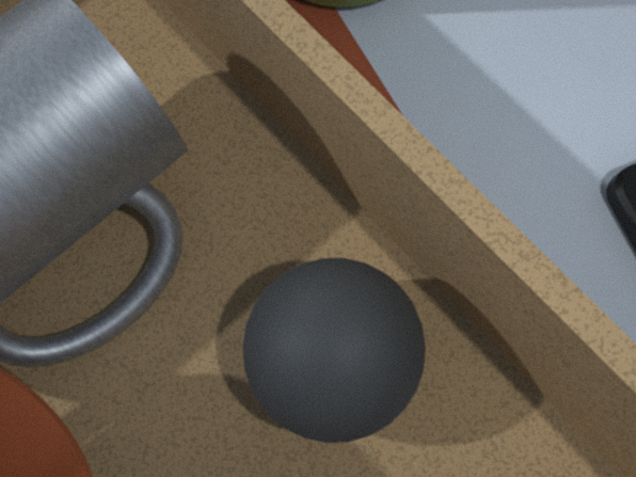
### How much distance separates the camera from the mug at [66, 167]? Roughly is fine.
Roughly 19 cm.

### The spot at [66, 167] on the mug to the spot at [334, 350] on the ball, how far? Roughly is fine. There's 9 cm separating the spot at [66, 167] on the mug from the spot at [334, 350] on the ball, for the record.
According to the information above, 9 cm.

